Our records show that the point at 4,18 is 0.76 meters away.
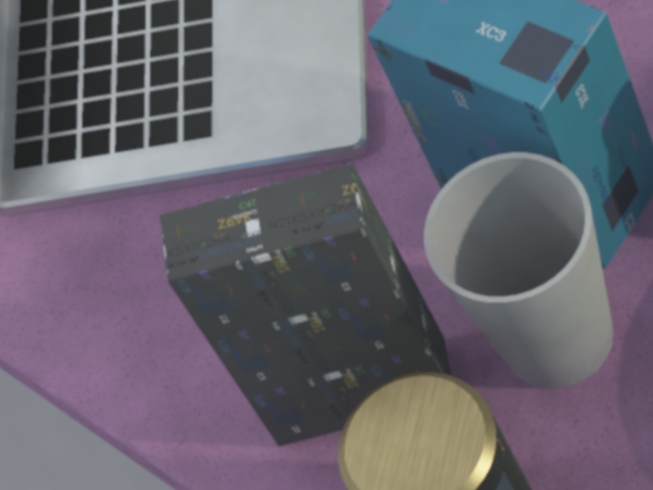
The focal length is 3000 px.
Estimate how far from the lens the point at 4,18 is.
No need to estimate: it's 0.76 meters.
